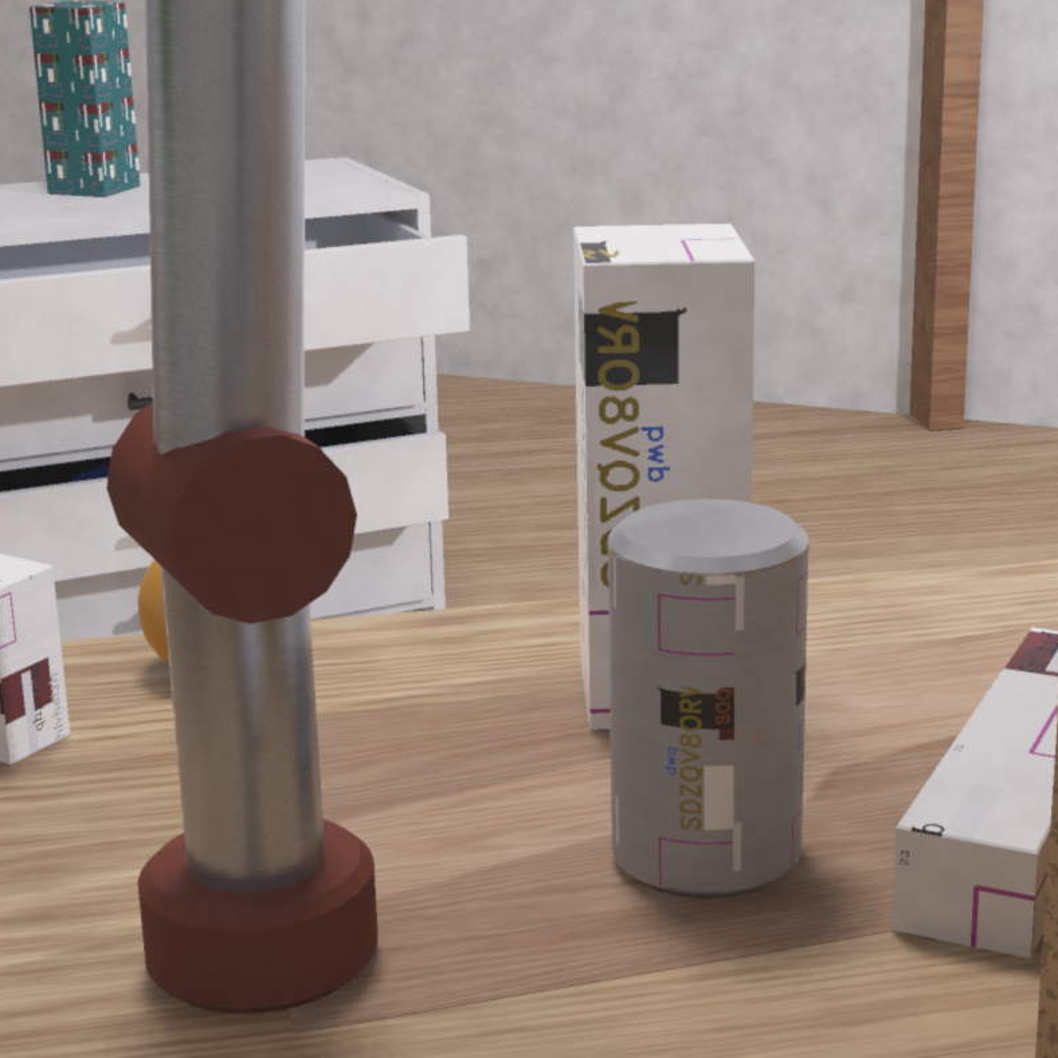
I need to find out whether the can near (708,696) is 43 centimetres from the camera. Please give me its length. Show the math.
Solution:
Depth ≈ 70.2 cm
Edge pixels: (708, 500), (708, 897)
Size in the image = 897 − 500 = 397 px
Focal length ≈ 2100 px
True size = depth × size in the image / focal length = 70.2 × 397 / 2100 = 13.3 cm
